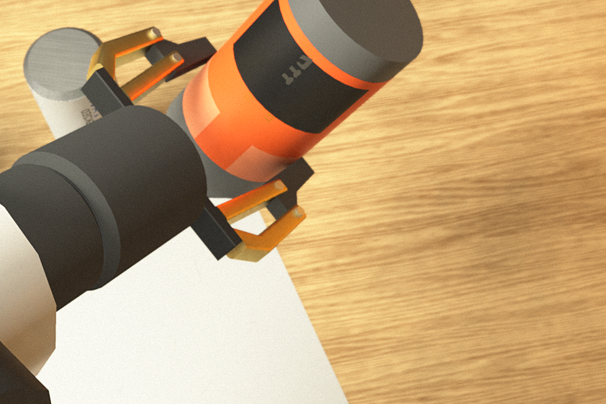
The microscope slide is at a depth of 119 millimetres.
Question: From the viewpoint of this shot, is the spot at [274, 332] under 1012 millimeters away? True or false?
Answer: True

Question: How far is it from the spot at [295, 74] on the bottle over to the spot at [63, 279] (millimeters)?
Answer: 137

